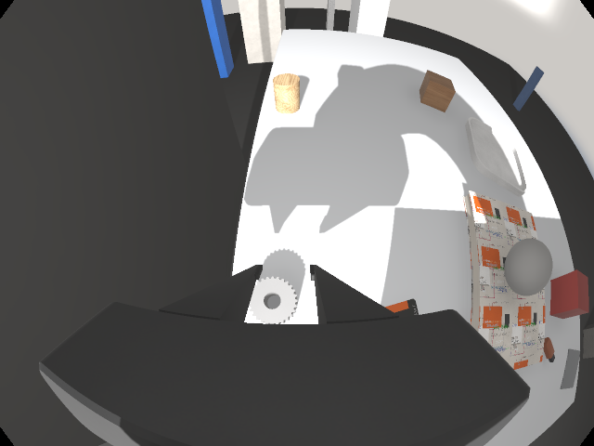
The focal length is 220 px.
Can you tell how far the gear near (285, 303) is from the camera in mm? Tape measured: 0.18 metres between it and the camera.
180 millimeters
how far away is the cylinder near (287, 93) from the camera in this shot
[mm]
~278 millimeters
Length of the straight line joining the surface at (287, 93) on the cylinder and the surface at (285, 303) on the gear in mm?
~268 millimeters
